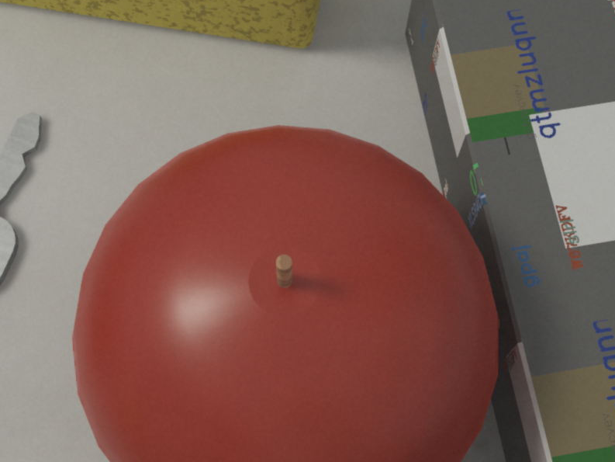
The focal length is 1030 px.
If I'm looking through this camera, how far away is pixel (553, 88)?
I'd estimate 8.9 in.
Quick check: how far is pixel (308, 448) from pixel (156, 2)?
Approximately 5.3 in.
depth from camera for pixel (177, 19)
Pixel (177, 19) sits about 10.5 in away.
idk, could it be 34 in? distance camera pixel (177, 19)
Roughly 10.5 in.
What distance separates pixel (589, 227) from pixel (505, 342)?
Roughly 1.2 in.
